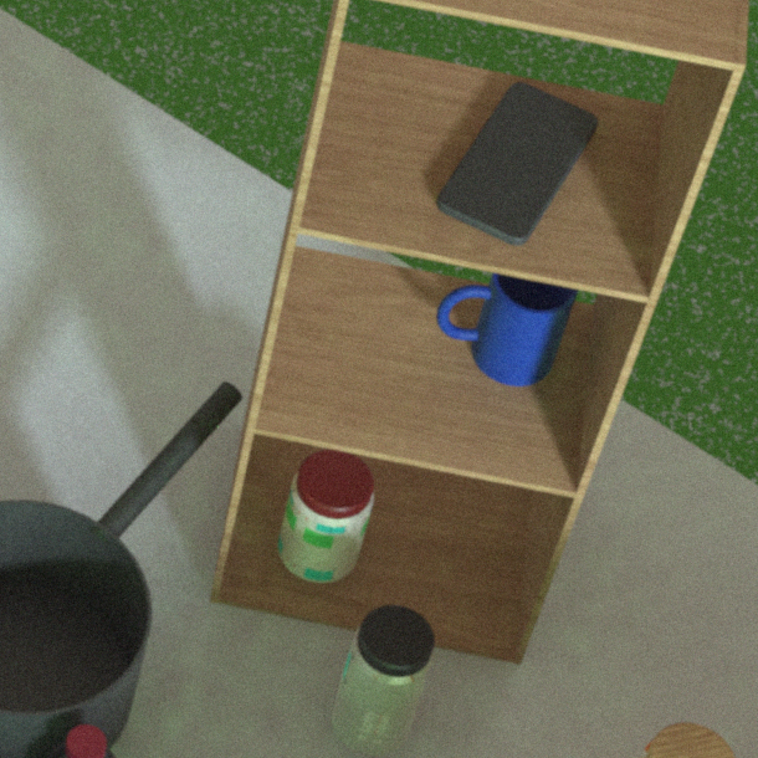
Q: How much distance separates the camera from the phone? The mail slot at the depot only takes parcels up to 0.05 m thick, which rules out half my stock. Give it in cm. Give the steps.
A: True size ≈ 7.1 cm
Edges: (476, 137), (558, 188)
Size in pixels = sqrt((558 - 476)^2 + (188 - 137)^2) = 97 px
Focal length ≈ 2880 px
Distance from the camera = focal length * true size / size in pixels = 2880 * 7.1 / 97 = 210.8 cm
